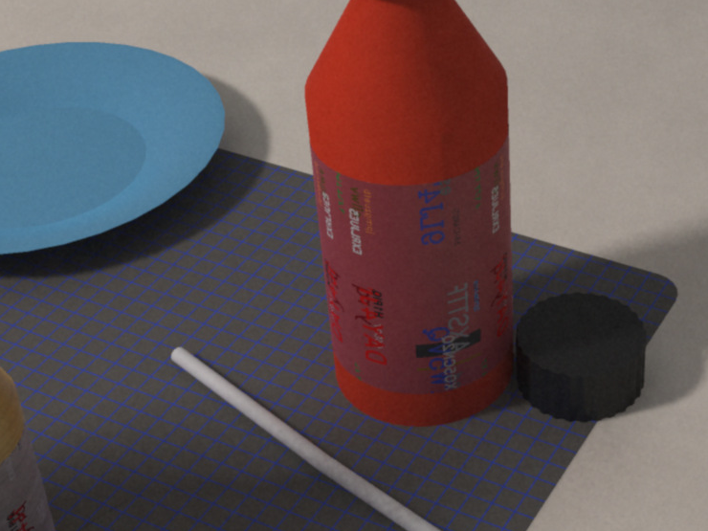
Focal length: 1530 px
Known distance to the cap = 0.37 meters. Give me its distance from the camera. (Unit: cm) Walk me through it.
Depth ≈ 37.0 cm (as stated)
No estimate is needed, so the answer is 37.0 cm.
